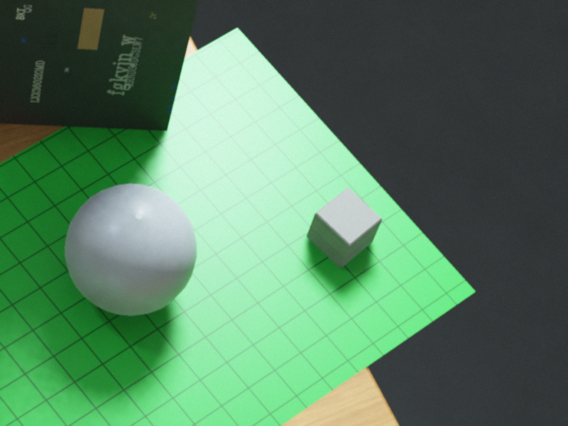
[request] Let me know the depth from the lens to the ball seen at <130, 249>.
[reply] It's roughly 101.9 cm from the lens.
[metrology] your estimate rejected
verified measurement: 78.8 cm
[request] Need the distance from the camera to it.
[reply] The camera is 78.8 cm from the ball seen at <130, 249>.
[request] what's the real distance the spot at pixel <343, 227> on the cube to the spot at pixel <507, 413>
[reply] I get 79.3 cm.
